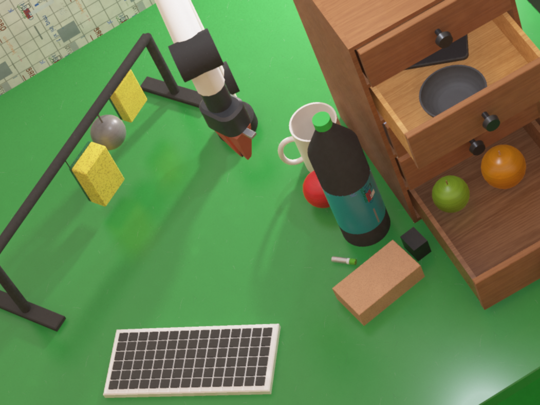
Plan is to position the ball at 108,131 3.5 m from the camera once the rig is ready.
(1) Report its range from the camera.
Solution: Relative to the camera, the ball at 108,131 sits at a depth of 3.01 m.
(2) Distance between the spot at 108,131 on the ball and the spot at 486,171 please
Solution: Going straight from the spot at 108,131 on the ball to the spot at 486,171 covers 0.7 m.
